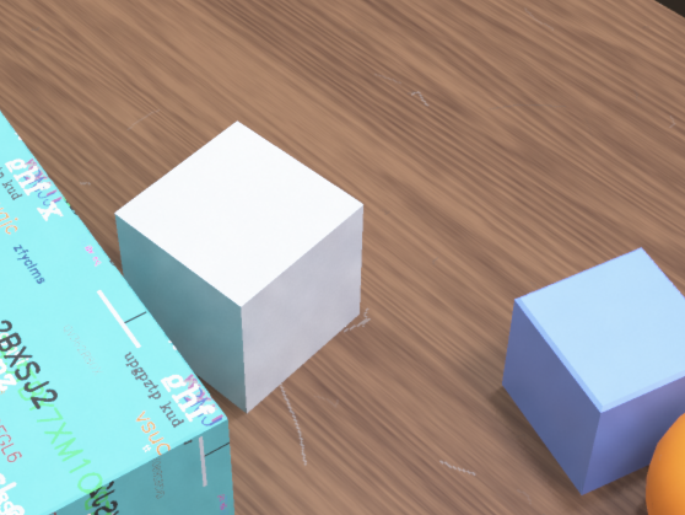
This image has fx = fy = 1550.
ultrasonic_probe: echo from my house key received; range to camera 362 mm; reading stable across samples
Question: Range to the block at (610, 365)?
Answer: 467 mm.

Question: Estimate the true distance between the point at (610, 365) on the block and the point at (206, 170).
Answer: 142 mm.

